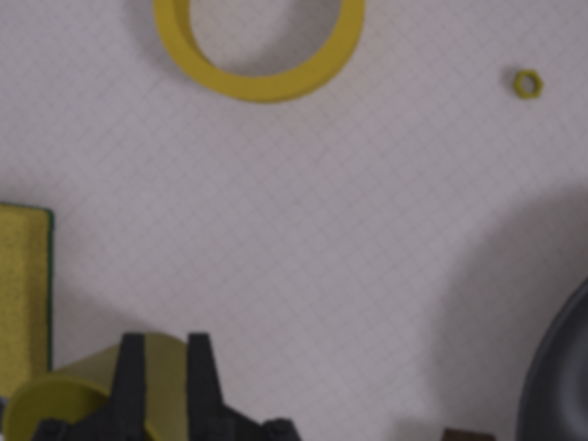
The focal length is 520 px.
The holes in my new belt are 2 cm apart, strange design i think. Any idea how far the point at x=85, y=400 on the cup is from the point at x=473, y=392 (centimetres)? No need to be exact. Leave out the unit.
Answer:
20
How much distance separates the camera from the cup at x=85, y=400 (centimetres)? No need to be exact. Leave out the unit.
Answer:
24
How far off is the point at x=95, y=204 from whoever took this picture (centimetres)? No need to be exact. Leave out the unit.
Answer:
26
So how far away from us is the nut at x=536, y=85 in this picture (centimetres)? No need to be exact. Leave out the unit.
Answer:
22
